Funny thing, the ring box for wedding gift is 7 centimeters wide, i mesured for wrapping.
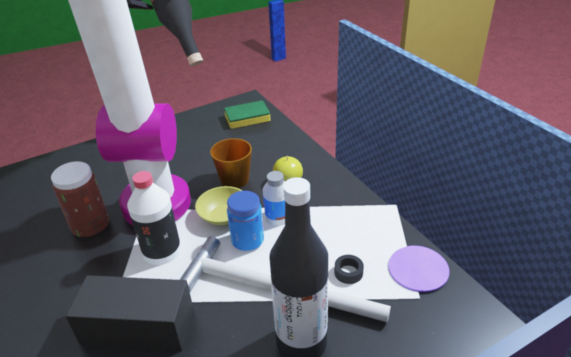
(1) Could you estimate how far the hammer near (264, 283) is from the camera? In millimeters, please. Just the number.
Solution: 818
